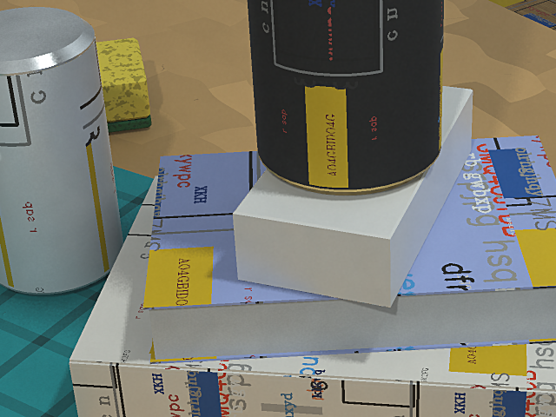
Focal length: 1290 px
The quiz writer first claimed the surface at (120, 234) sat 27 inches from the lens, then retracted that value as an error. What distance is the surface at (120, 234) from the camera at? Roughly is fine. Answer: approximately 24 inches
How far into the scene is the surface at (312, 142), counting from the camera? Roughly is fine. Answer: approximately 19 inches
